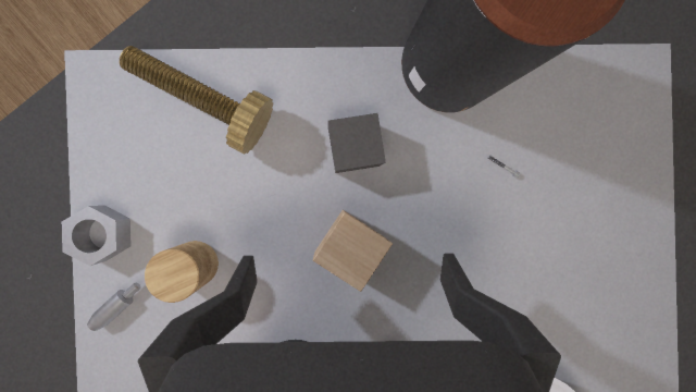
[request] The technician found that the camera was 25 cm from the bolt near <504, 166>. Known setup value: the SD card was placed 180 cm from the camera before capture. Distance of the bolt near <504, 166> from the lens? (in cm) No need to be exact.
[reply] 25 cm.
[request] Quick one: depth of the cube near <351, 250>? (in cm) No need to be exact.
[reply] About 21 cm.
